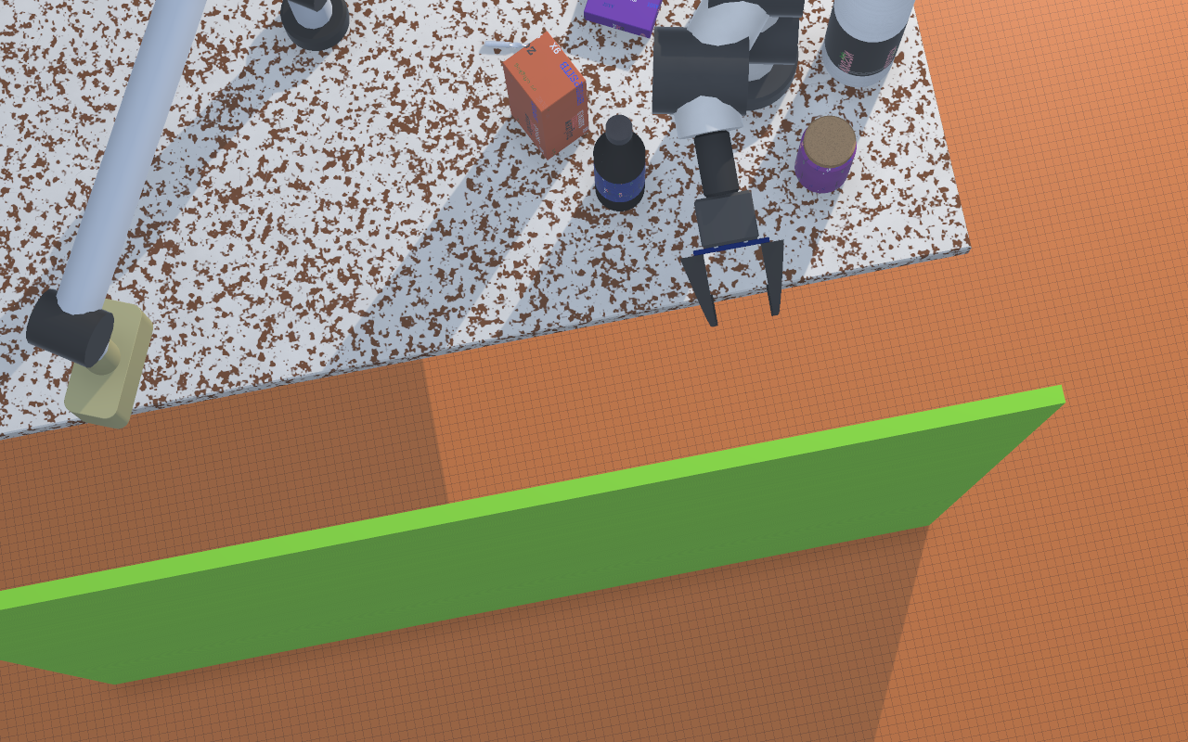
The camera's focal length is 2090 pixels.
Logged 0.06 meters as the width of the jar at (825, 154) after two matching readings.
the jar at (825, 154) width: 0.06 meters.
